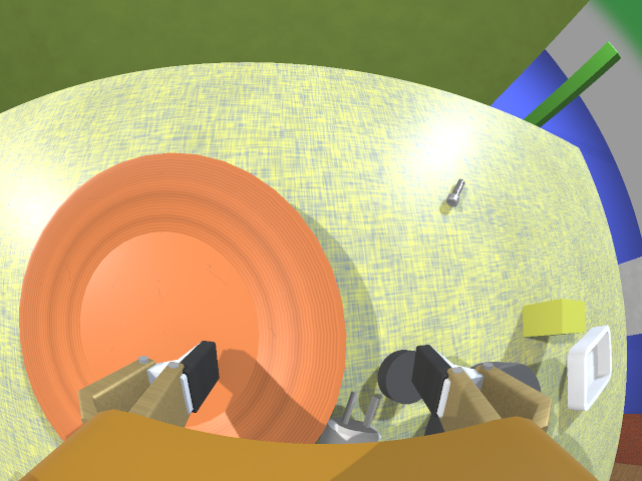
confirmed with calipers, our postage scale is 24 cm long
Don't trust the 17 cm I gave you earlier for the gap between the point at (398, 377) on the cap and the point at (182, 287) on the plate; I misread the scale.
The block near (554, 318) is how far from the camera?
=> Close to 15 cm.
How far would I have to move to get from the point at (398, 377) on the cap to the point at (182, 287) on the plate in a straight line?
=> I get 13 cm.
